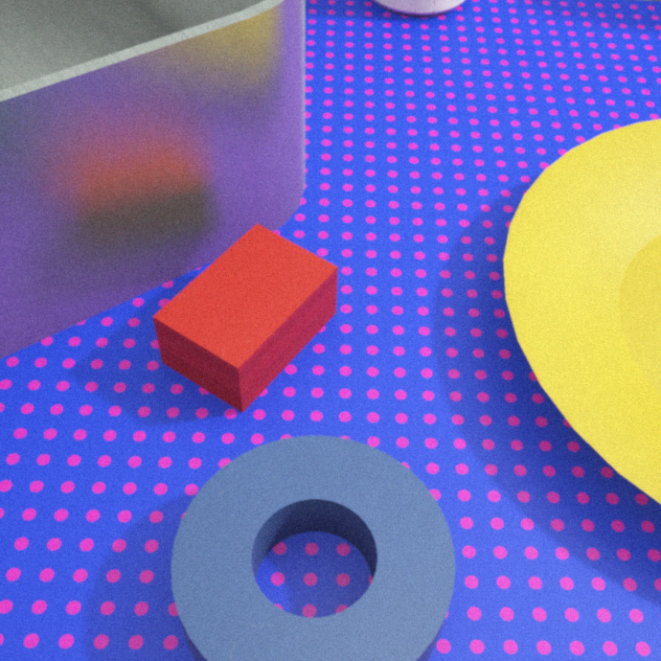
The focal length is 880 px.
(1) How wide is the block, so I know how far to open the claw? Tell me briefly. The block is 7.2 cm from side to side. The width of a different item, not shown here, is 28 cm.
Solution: 7.2 cm wide.
